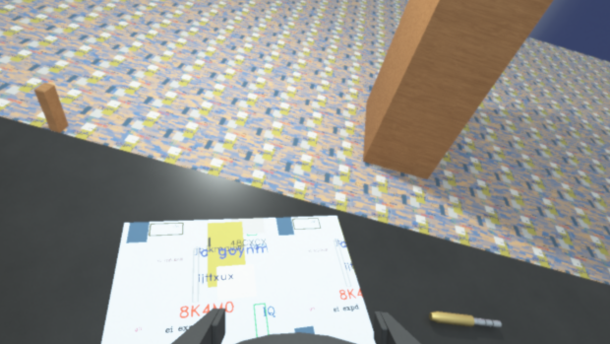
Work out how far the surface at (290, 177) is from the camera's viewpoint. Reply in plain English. I'd estimate 62 in.
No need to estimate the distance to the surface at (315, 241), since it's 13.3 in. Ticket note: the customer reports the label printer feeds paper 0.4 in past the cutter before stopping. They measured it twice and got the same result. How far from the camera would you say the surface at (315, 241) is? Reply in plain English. Depth: 13.3 in.
